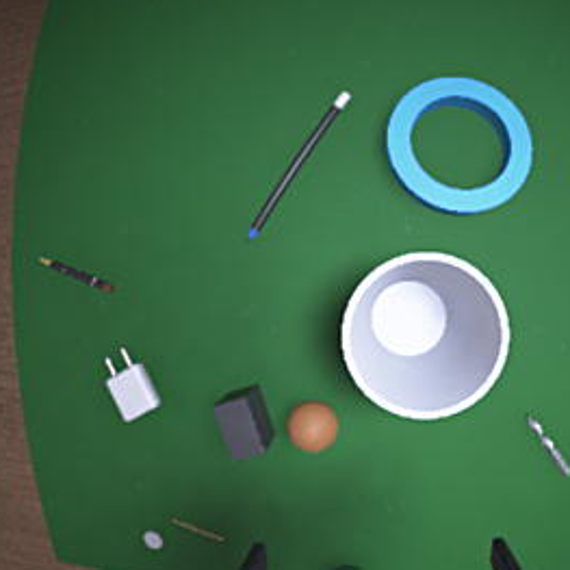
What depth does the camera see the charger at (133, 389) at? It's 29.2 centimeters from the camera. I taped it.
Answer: 29.2 centimeters
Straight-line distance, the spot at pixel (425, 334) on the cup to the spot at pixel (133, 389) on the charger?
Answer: Roughly 19.3 centimeters
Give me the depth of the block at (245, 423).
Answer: Roughly 25.5 centimeters
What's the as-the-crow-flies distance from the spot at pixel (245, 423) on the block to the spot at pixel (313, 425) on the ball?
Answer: Roughly 3.9 centimeters
